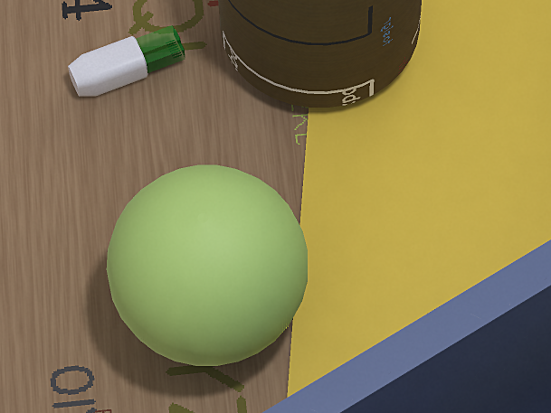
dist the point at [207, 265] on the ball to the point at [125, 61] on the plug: 12 centimeters
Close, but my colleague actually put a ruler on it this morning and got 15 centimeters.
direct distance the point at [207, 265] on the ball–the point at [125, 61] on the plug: 15 centimeters
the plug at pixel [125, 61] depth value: 97 centimeters
